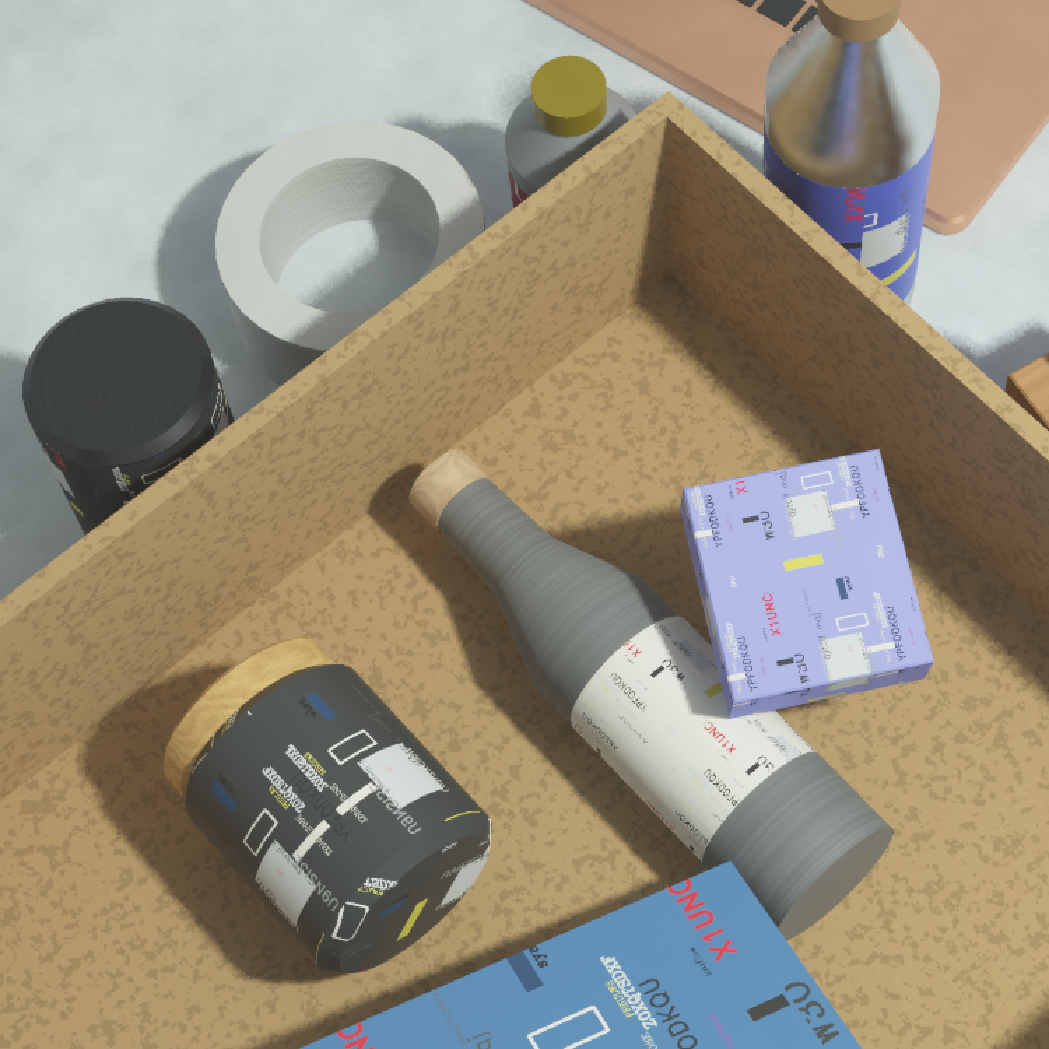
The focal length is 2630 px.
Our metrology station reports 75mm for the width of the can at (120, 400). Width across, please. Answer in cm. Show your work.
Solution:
True size = 7.5 cm (given)
So the width is 7.5 cm.
